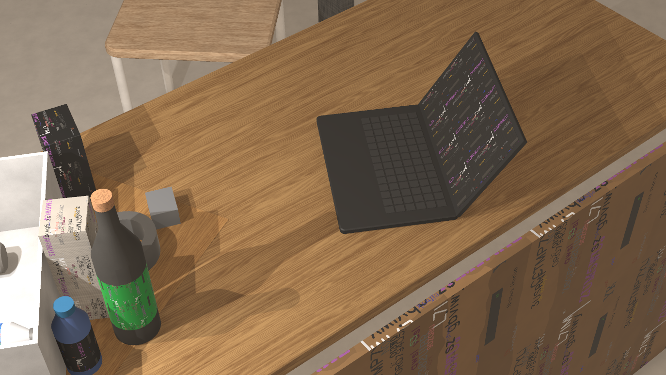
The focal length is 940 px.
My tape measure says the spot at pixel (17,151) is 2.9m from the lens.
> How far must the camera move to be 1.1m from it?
1.8m
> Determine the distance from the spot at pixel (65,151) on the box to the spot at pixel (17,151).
around 1.35m
